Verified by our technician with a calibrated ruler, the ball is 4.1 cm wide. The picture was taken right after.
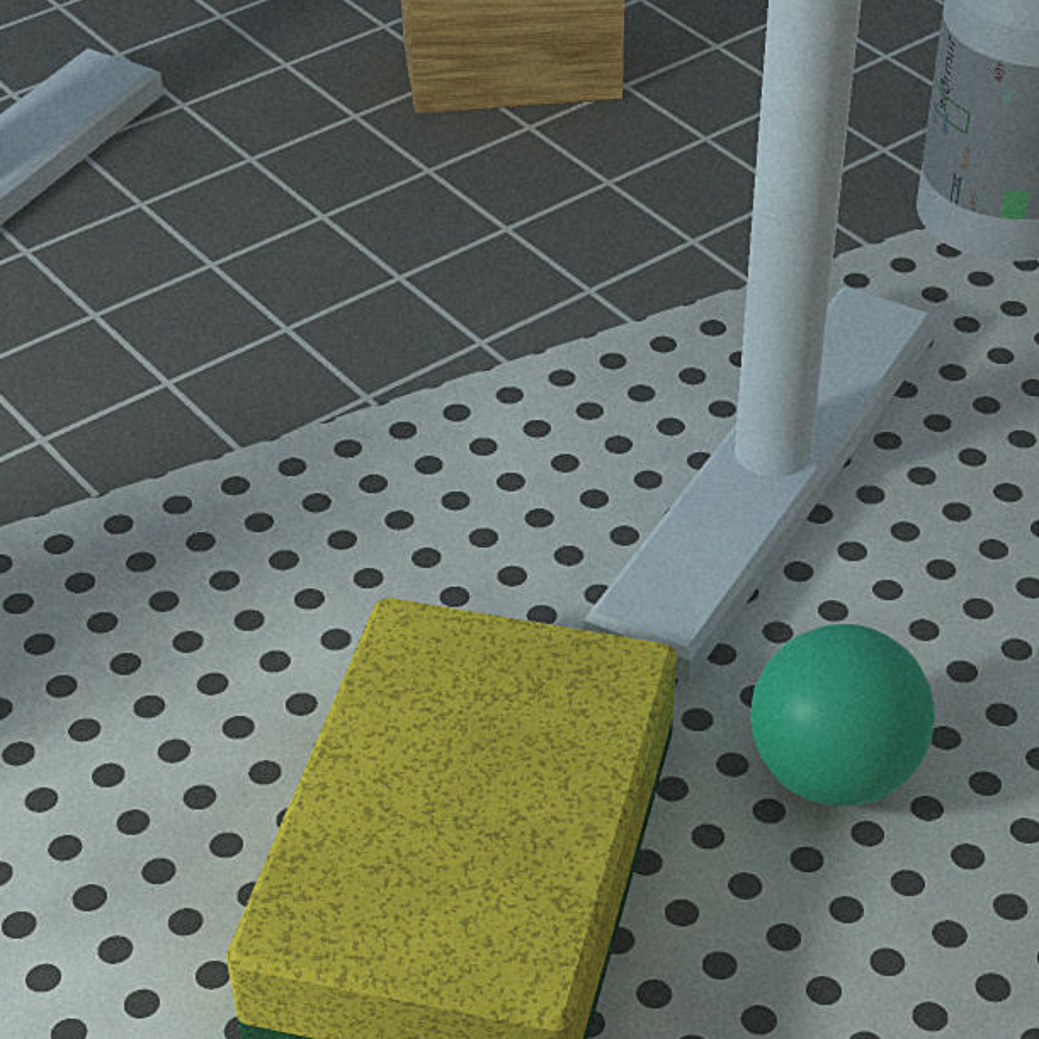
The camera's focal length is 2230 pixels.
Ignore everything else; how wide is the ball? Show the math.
True size = 4.1 cm (given)
There's nothing to calculate: the width is 4.1 cm.
